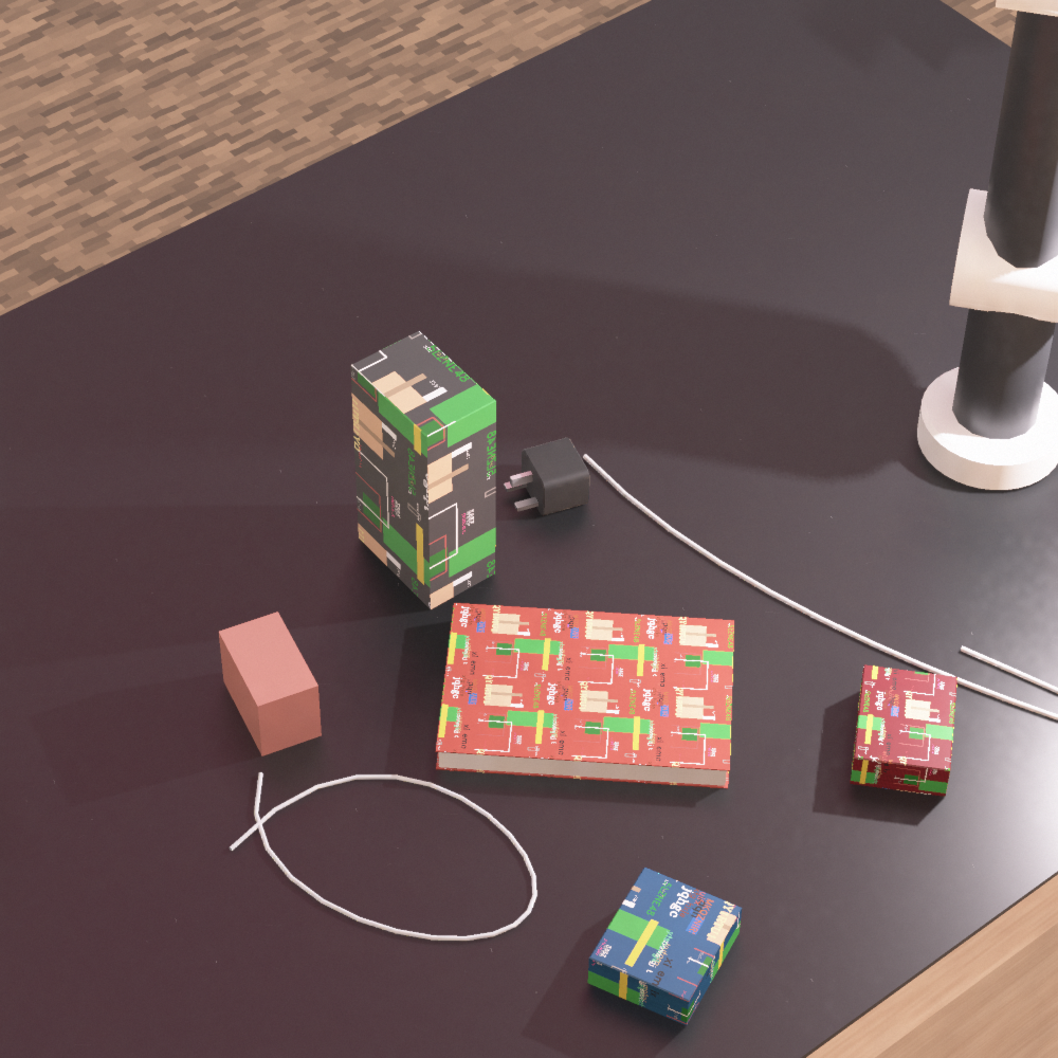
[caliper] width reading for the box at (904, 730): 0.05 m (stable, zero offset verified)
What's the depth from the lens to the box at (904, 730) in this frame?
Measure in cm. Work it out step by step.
Physical span = 5.0 cm (given)
Opposite edges: (856, 724), (952, 736)
Apparent span = √((952 - 856)² + (736 - 724)²) = 97 px
Focal length ≈ 2800 px
Distance = focal length · physical span / apparent span = 2800 · 5.0 / 97 = 144.3 cm
